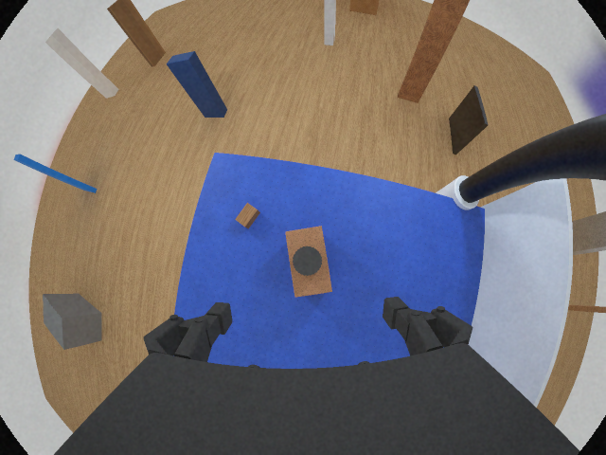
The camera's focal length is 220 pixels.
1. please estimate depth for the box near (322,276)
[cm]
Approximately 37.8 centimeters.
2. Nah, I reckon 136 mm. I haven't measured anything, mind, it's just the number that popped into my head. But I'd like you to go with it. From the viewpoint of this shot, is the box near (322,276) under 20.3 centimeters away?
No.
